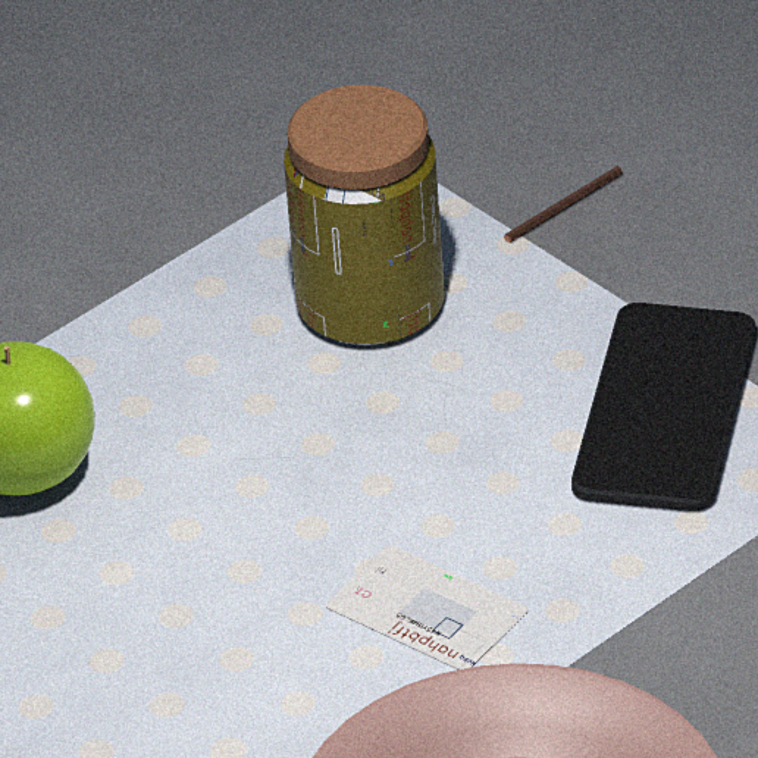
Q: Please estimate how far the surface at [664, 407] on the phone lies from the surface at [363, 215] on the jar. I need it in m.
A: roughly 0.18 m
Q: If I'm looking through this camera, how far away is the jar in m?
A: roughly 2.83 m
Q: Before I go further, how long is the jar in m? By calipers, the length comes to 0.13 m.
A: 0.13 m
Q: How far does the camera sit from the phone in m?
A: roughly 2.76 m
